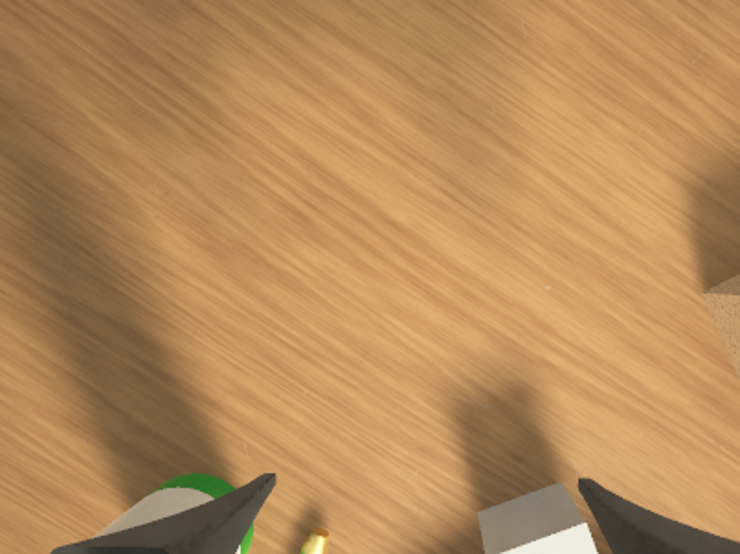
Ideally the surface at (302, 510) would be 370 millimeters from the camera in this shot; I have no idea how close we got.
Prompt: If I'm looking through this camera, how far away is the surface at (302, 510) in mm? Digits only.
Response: 222

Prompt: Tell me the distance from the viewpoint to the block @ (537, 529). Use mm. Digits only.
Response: 181

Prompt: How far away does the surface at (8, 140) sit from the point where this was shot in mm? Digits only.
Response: 236

